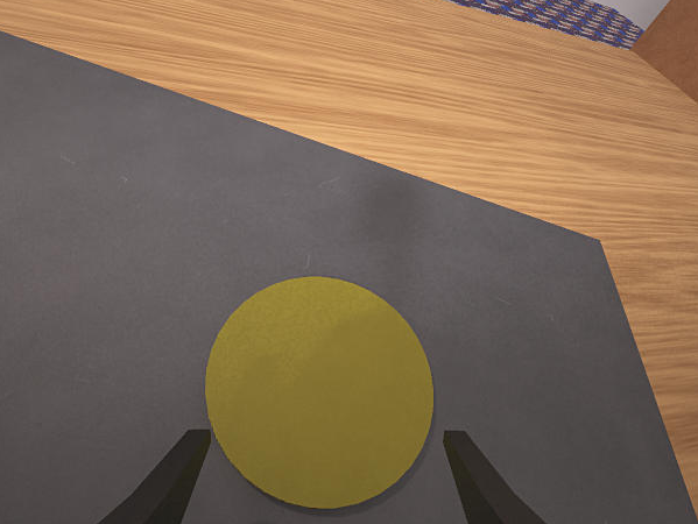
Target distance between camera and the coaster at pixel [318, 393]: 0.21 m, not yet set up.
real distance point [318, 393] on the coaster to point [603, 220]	0.297 m
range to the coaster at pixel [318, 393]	0.159 m
